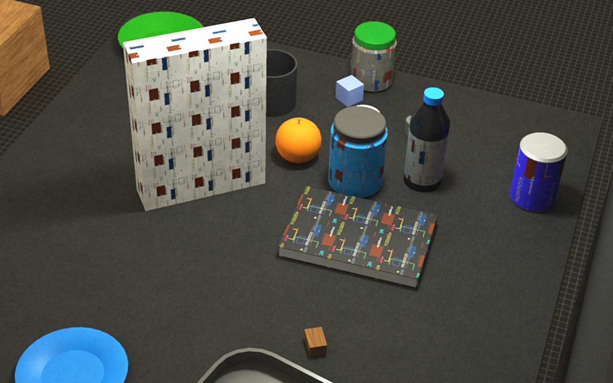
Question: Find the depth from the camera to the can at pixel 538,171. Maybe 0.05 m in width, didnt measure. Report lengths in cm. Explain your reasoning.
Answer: True span ≈ 7.2 cm
Opposite edges: (515, 166), (560, 177)
Span in pixels = √((560 − 515)² + (177 − 166)²) = 46 px
Focal length ≈ 1090 px
Depth = focal length × true span / span in pixels = 1090 × 7.2 / 46 = 170.6 cm
